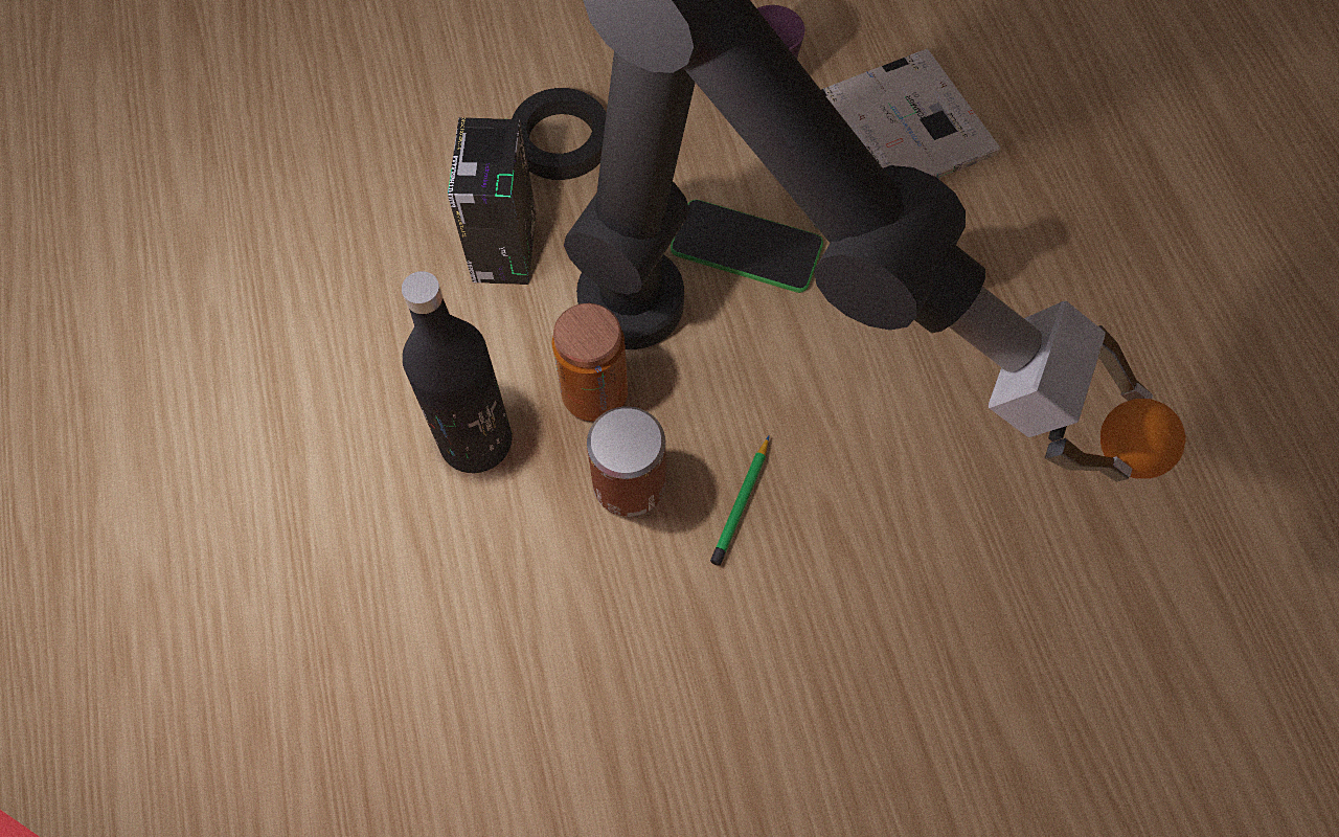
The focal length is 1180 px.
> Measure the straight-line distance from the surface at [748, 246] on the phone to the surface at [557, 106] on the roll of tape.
About 291 millimetres.
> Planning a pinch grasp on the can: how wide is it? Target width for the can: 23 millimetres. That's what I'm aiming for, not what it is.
About 70 millimetres.
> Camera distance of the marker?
About 1179 millimetres.
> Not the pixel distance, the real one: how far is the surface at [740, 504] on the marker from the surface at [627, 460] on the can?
About 148 millimetres.
